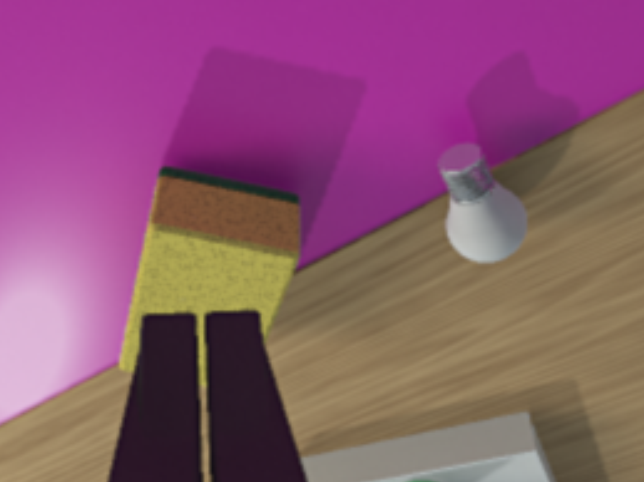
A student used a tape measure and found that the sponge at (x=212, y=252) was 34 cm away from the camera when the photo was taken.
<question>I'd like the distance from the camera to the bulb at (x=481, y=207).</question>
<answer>34.7 cm</answer>
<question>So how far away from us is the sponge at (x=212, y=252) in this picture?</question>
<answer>34 cm</answer>
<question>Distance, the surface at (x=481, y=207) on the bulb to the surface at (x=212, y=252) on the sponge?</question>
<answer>10.5 cm</answer>
